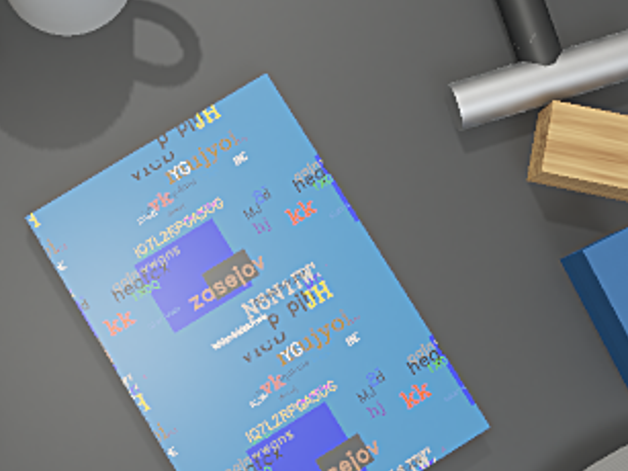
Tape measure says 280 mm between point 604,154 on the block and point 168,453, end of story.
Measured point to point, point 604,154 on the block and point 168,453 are 280 mm apart.
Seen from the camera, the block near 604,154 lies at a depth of 779 mm.
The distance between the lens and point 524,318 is 800 mm.
